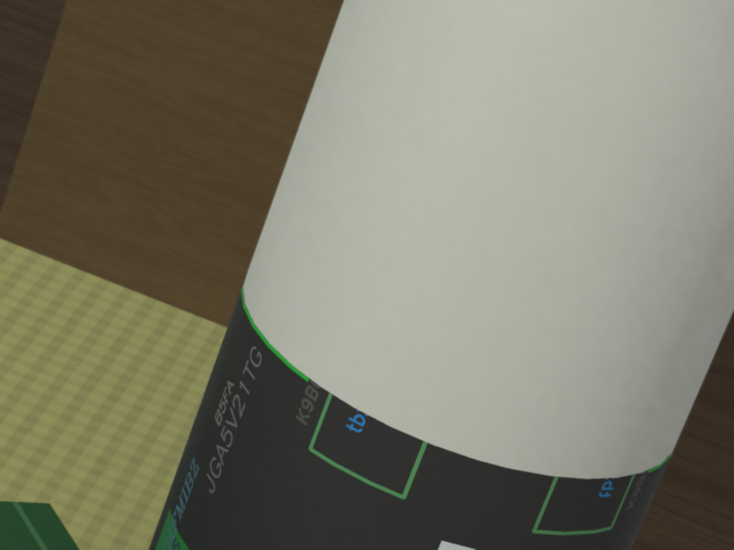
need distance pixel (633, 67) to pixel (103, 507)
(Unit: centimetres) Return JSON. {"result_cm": 33.3}
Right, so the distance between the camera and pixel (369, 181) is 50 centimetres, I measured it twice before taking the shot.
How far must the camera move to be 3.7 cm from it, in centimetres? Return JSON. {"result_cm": 46.3}
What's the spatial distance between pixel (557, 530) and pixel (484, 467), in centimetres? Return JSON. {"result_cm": 2.2}
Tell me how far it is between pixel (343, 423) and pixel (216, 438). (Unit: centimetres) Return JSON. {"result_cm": 3.7}
